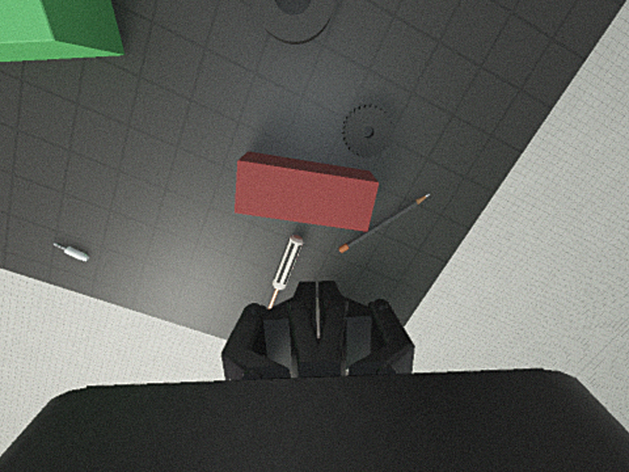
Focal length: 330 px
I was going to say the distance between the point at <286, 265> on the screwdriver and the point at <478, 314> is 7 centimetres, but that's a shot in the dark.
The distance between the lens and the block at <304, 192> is 30 centimetres.
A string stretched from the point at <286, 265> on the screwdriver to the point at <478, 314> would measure 112 centimetres.
